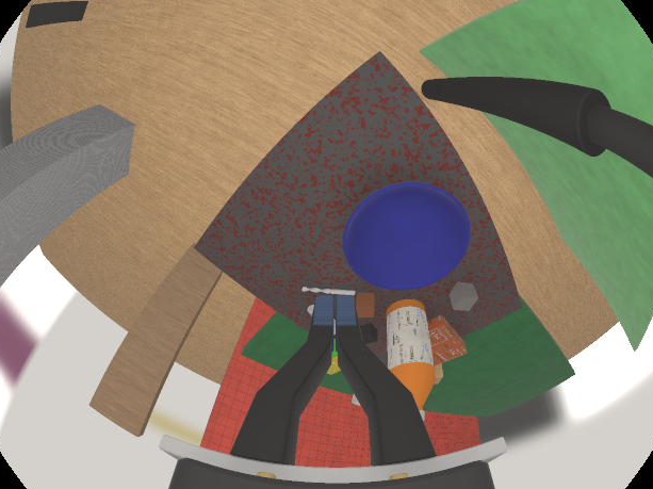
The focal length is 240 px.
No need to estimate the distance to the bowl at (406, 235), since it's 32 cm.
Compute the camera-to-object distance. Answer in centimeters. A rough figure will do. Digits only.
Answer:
32
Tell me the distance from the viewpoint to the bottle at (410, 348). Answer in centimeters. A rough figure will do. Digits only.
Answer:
32
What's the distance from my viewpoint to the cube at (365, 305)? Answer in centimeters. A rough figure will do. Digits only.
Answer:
38
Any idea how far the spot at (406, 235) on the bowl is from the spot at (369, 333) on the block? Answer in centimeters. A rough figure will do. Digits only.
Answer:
22
